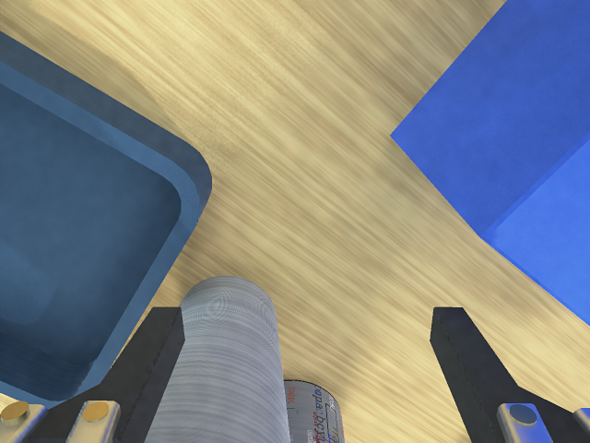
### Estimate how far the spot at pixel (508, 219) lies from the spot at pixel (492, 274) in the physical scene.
around 12.8 cm

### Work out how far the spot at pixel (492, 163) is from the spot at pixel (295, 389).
around 15.6 cm

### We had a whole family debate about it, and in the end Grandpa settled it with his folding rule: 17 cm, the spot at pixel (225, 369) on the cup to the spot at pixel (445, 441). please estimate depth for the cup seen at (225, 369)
around 14.6 cm

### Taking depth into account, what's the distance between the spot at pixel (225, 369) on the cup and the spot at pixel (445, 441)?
17 cm

